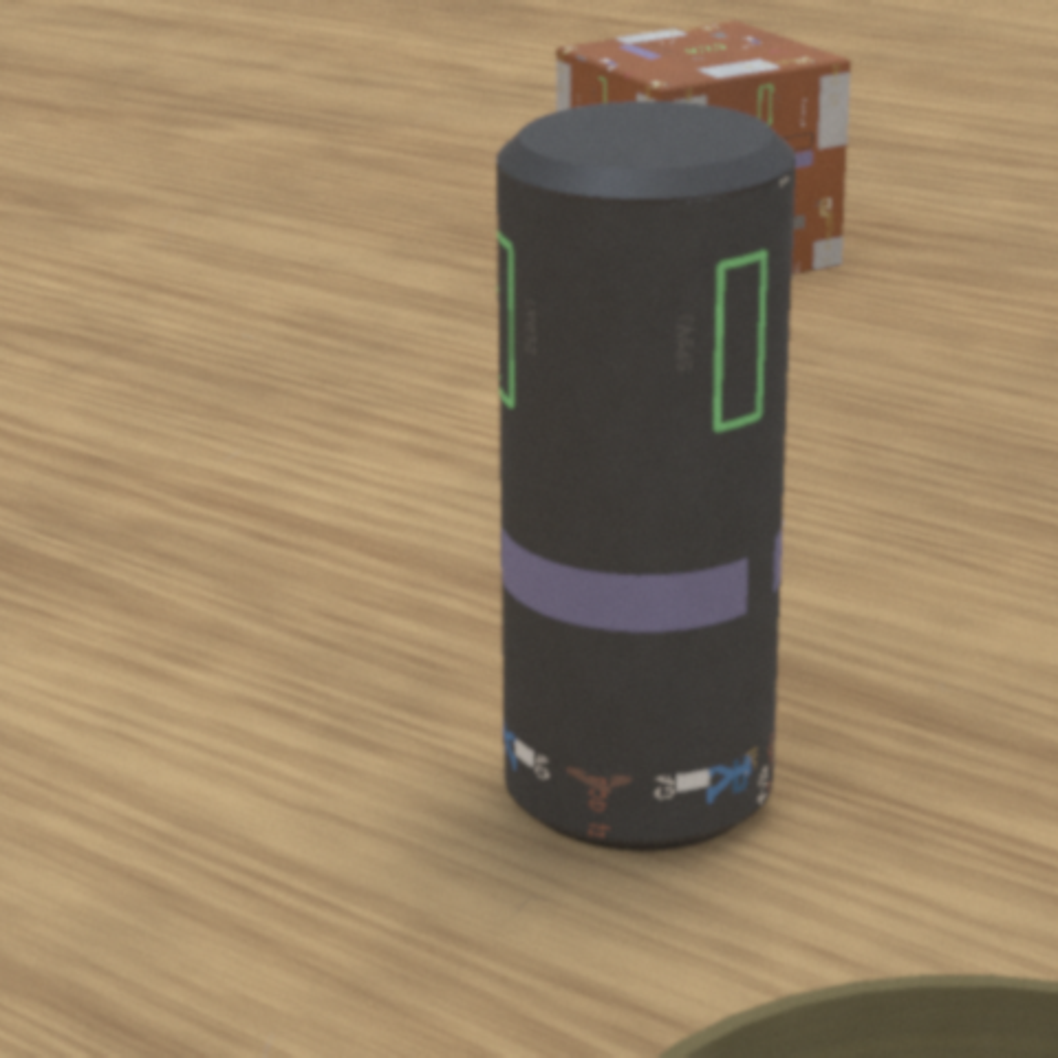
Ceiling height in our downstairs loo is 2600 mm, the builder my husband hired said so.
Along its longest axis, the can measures 139 mm.
